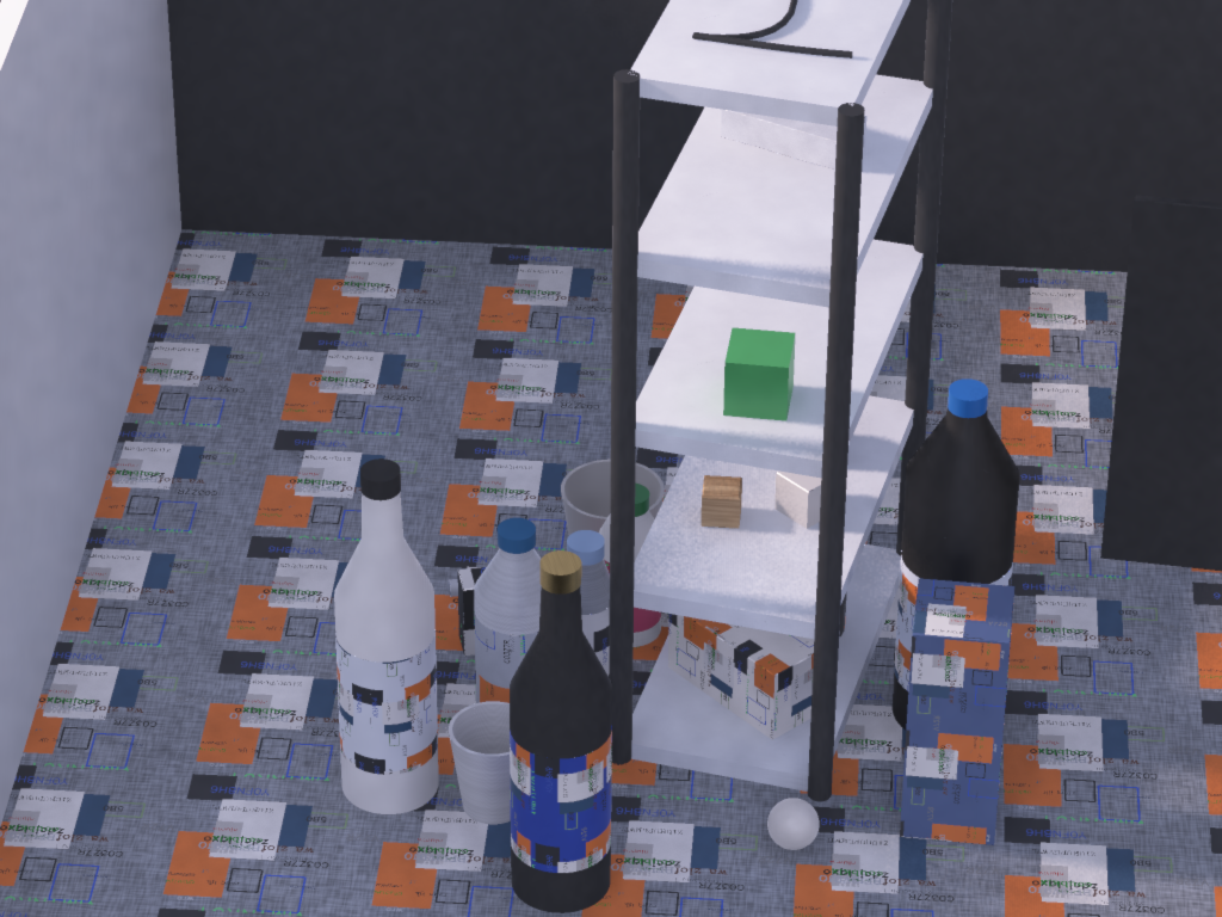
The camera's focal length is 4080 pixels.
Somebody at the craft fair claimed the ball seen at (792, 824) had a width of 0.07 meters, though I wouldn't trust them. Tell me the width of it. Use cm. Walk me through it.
Depth: about 312.2 cm
Endpoints: (775, 842), (811, 806)
Size in pixels = sqrt((811 - 775)^2 + (842 - 806)^2) = 51 px
Real size = depth * size in pixels / focal length = 312.2 * 51 / 4080 = 3.9 cm
